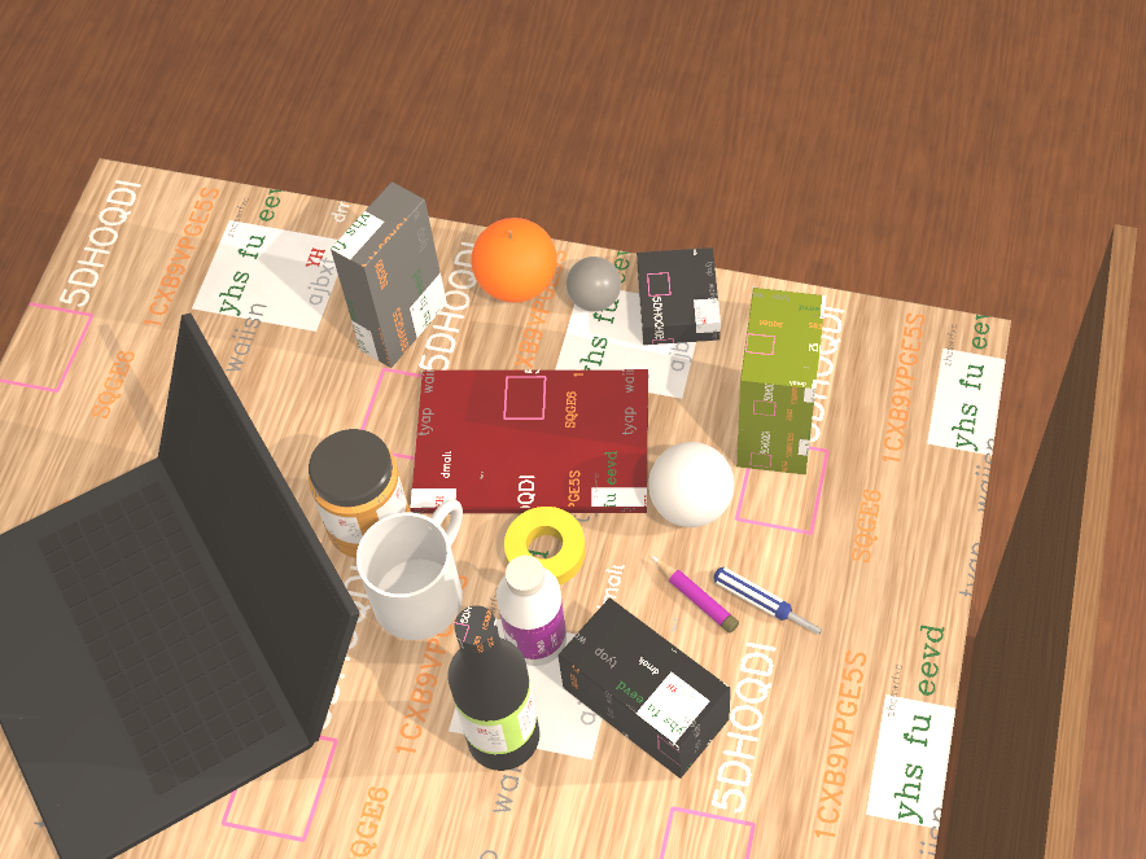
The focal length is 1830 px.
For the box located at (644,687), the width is 0.09 metres.
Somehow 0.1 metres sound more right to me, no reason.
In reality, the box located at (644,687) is 0.09 metres wide.
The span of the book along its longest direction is 0.21 metres.
